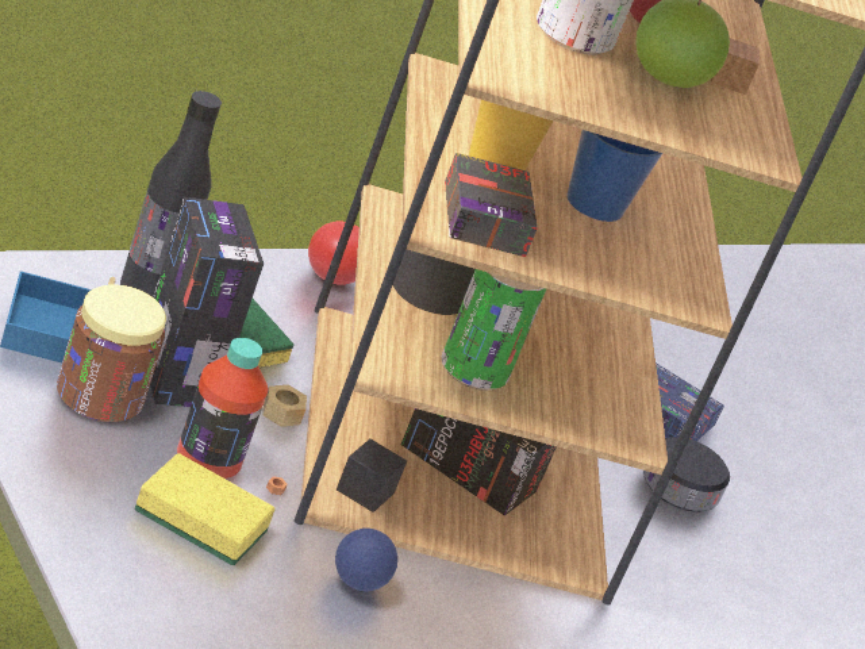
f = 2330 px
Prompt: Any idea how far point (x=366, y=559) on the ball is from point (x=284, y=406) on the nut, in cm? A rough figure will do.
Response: 25 cm

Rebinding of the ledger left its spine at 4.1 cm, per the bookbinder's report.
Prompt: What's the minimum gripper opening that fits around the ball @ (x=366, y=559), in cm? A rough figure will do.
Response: 5 cm

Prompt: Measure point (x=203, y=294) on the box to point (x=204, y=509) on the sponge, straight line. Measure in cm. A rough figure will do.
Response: 21 cm

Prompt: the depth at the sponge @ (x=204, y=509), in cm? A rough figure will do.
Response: 208 cm

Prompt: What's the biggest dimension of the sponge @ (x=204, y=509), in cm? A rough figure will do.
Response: 11 cm

